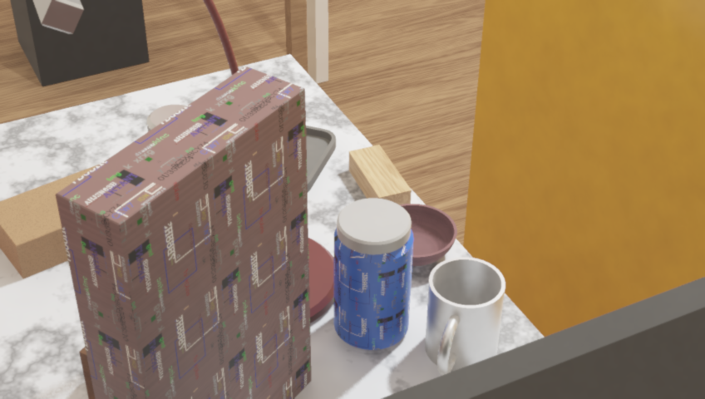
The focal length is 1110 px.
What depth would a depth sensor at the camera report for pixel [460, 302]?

106.3cm

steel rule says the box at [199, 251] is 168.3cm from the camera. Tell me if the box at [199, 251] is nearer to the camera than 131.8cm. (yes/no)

No

